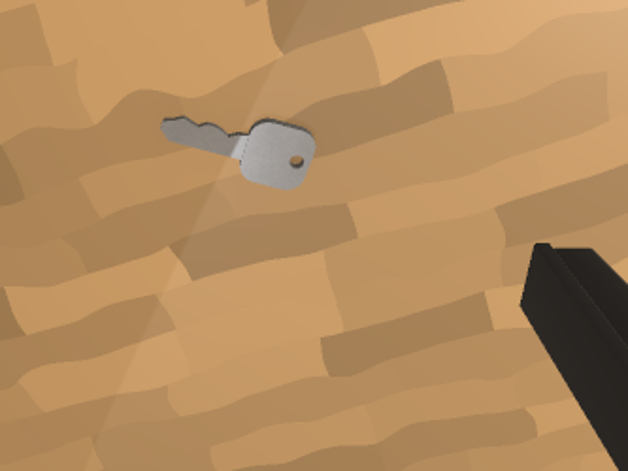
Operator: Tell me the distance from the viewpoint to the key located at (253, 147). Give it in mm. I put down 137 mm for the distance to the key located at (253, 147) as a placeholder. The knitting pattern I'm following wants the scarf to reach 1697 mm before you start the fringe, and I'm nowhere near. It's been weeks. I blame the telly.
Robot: 195 mm
